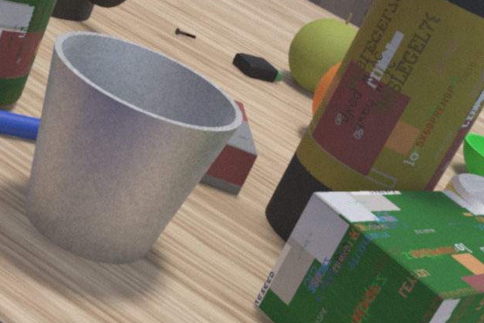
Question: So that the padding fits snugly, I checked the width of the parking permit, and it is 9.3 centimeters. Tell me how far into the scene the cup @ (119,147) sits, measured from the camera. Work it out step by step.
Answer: Actual size ≈ 7.1 cm
Edge pixels: (41, 115), (192, 190)
Size in pixels = sqrt((192 - 41)^2 + (190 - 115)^2) = 169 px
Focal length ≈ 880 px
Depth = focal length * actual size / size in pixels = 880 * 7.1 / 169 = 37.0 cm
